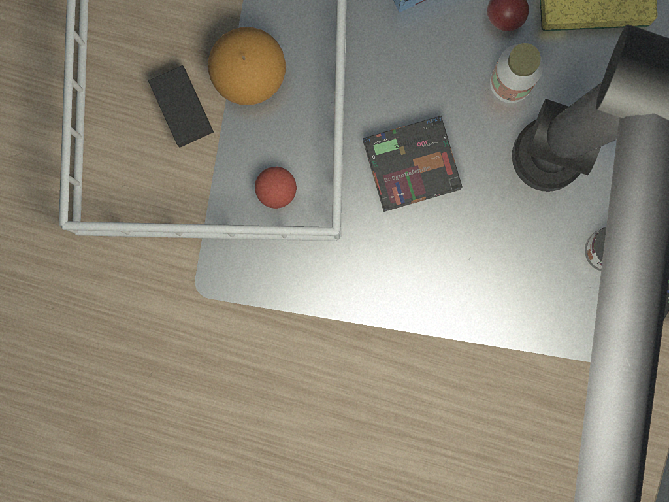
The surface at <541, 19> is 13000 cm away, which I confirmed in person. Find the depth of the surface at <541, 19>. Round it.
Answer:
That 13000 cm doesn't fit this picture. I'd estimate 152 cm.
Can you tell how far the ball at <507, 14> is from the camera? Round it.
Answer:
That's 149 cm.
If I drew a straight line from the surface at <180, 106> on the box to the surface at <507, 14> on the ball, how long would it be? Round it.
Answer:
Estimated: 35 cm.
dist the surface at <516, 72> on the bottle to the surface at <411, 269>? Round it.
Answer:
roughly 24 cm
